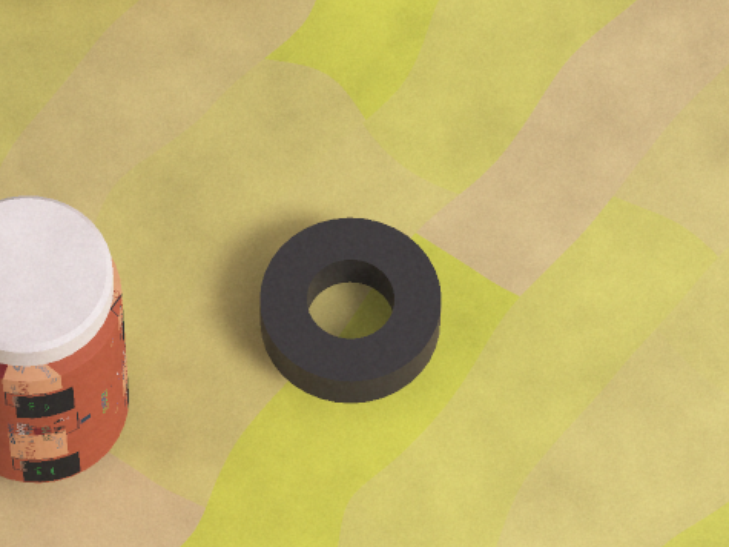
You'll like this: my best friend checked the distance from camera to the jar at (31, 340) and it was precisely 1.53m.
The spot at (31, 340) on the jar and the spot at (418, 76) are 0.19m apart.
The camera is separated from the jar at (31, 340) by 1.53m.
